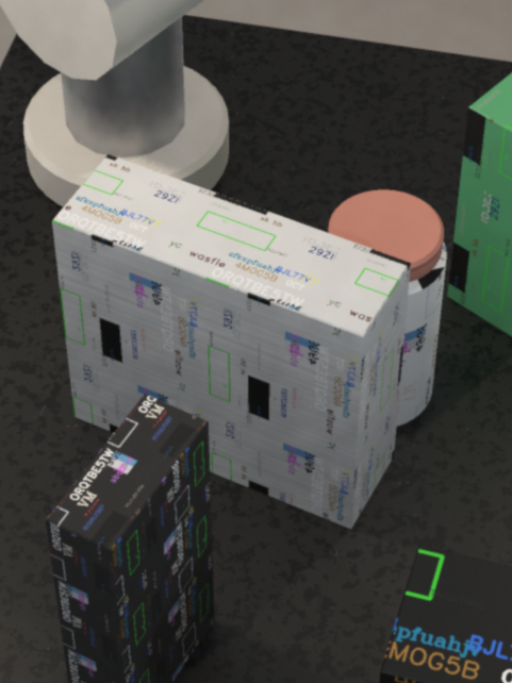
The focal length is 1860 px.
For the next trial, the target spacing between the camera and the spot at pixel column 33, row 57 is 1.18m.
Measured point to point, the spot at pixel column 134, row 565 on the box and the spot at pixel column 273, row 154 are 0.471m apart.
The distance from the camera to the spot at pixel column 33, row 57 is 1.362m.
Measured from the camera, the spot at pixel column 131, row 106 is 1.209m away.
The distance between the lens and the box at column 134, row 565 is 0.892m.
